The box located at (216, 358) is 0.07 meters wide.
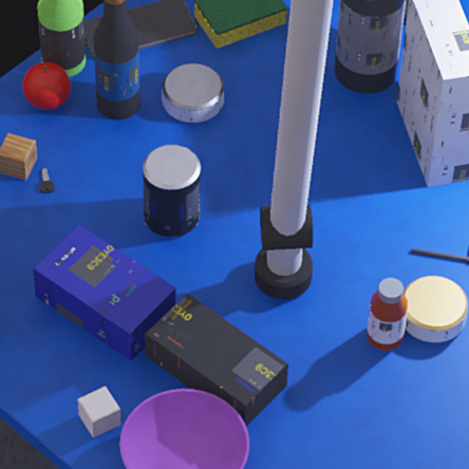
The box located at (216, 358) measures 0.07 meters across.
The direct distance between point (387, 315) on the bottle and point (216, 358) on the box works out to 0.17 meters.
